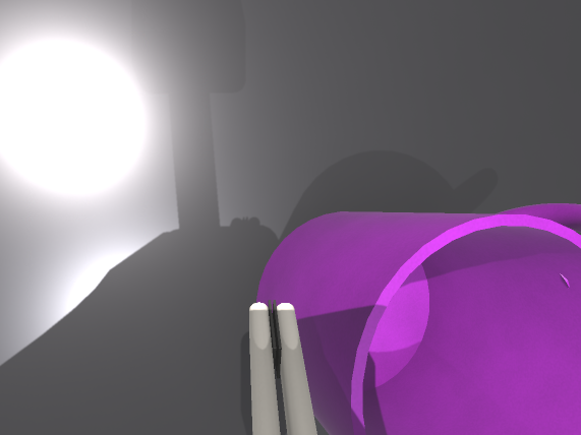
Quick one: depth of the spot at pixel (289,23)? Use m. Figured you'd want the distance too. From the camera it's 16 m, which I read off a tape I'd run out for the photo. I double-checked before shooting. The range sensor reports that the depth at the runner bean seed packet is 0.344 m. About 0.201 m, going by the photo. Is 16 m a typo?
